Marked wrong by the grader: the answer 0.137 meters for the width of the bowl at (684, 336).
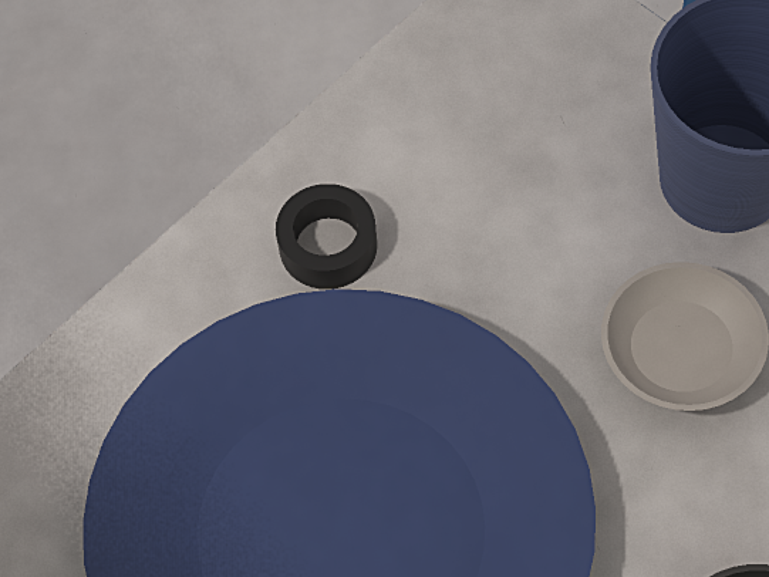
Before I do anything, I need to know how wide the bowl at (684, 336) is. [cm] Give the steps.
Depth ~ 80.1 cm
Opposite edges: (601, 336), (768, 336)
Apparent size = 768 - 601 = 167 px
Focal length ~ 1690 px
Actual size = depth * apparent size / focal length = 80.1 * 167 / 1690 = 7.9 cm
